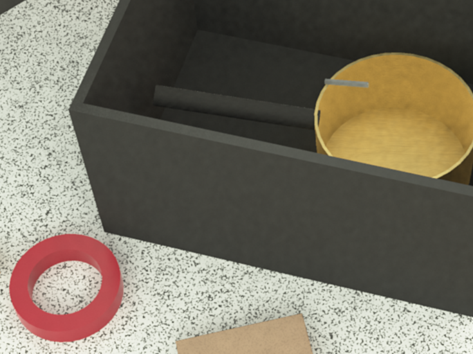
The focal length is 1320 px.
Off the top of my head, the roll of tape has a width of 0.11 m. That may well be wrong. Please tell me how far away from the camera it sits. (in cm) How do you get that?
Real size ≈ 11.3 cm
Endpoints: (12, 306), (119, 270)
Size in pixels = √((119 - 12)² + (306 - 270)²) = 113 px
Distance = focal length · real size / size in pixels = 1320 · 11.3 / 113 = 132.0 cm
